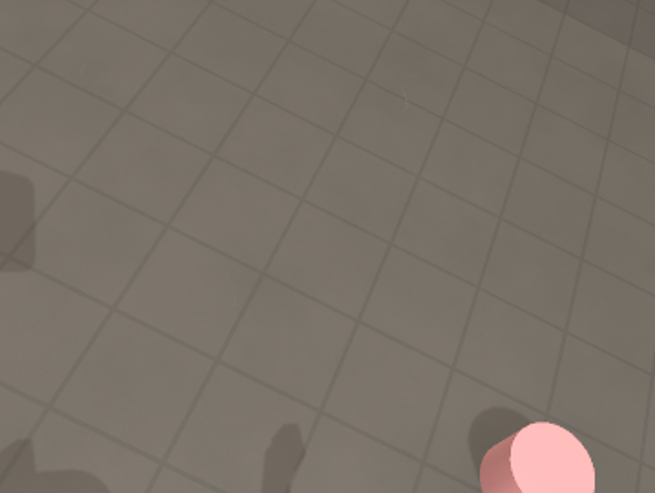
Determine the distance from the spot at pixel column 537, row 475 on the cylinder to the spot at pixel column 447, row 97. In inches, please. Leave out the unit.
7.6

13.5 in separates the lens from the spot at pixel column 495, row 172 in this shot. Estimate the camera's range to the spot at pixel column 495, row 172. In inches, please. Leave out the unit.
13.5

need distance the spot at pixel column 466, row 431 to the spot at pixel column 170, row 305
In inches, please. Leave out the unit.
4.7

